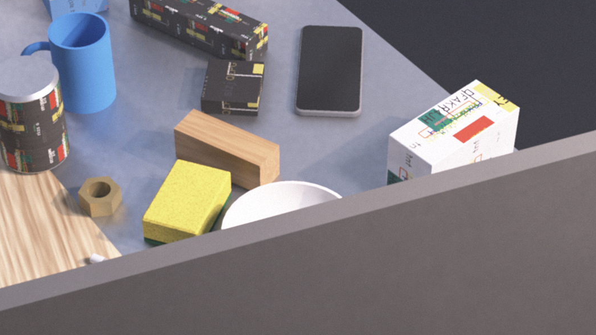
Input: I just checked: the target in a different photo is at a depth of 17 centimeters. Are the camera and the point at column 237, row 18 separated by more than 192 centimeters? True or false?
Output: false
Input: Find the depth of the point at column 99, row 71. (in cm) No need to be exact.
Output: 154 centimeters
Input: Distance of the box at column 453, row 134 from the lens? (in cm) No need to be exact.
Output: 144 centimeters
